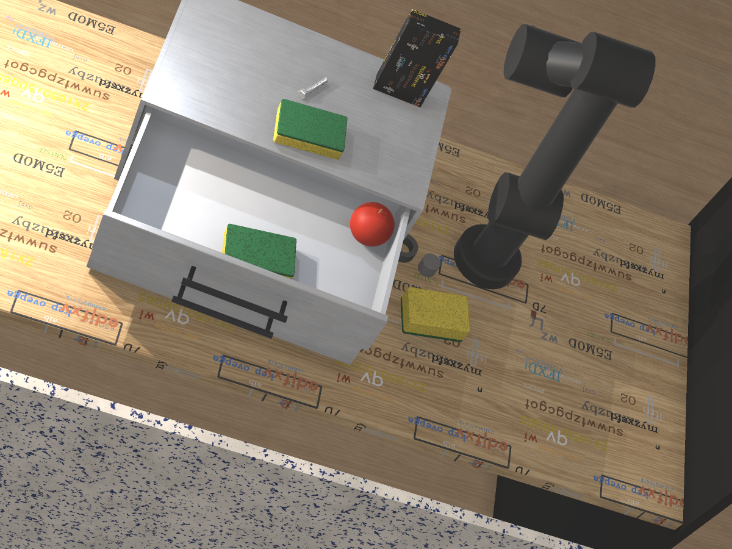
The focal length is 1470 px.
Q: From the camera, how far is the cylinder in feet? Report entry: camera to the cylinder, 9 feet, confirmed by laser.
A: 9
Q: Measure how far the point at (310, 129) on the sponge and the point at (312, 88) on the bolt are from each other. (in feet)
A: 0.4
